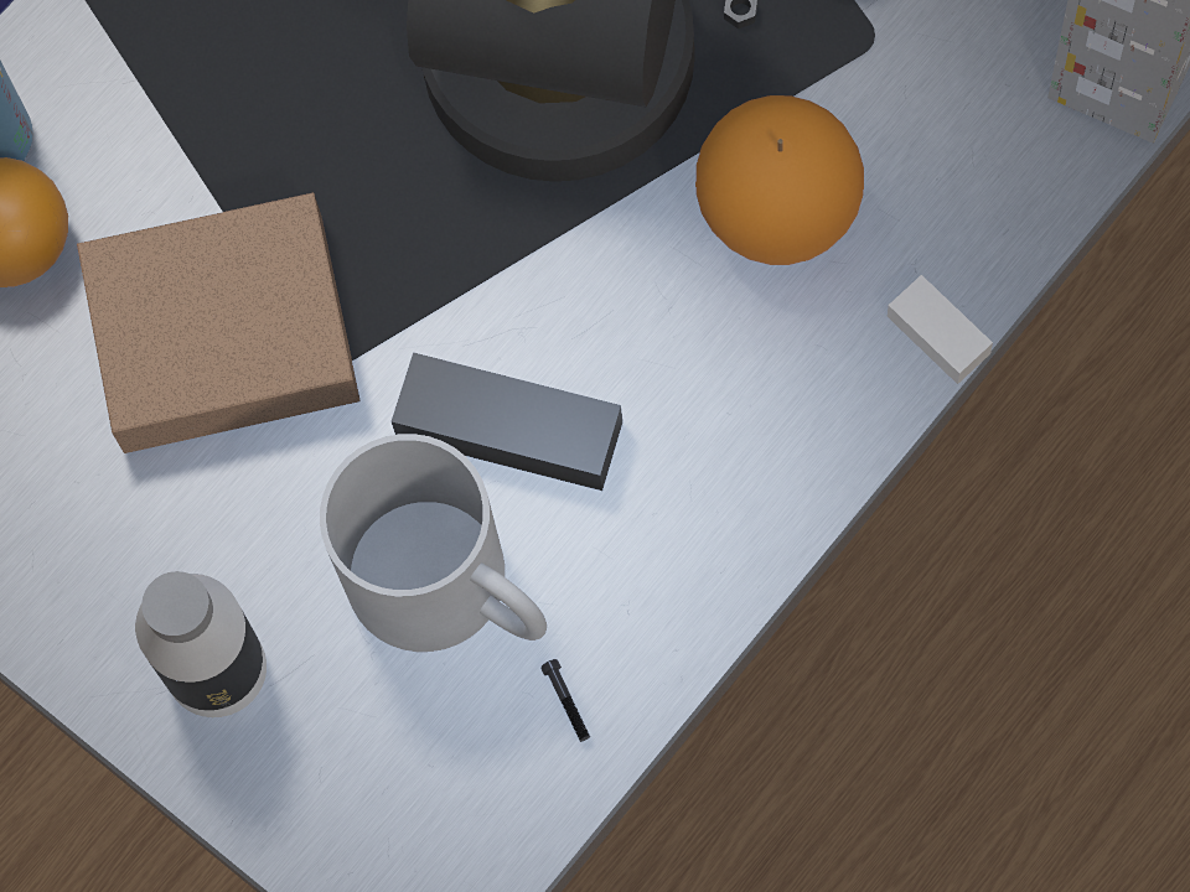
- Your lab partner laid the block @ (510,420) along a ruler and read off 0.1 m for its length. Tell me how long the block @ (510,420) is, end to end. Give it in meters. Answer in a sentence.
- It's 0.1 m.
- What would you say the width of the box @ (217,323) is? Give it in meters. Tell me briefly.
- 0.1 m
